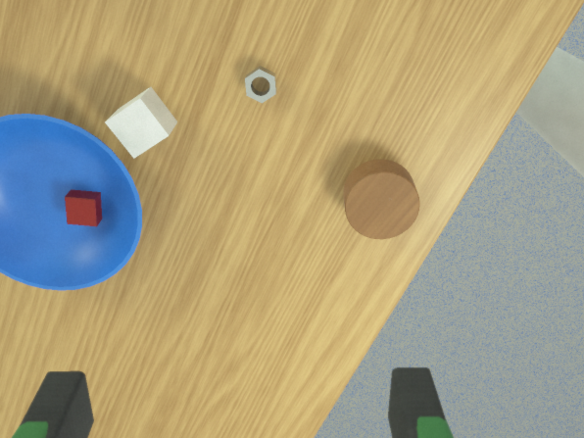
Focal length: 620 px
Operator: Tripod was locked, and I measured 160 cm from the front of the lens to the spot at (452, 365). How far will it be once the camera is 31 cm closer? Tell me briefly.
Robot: It works out to 129 cm.
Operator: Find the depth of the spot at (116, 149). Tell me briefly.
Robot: 49.4 cm from the camera.
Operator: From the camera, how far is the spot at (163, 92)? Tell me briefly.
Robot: 47.3 cm from the camera.
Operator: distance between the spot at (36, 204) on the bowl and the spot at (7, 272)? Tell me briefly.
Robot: Straight line: 6 cm.
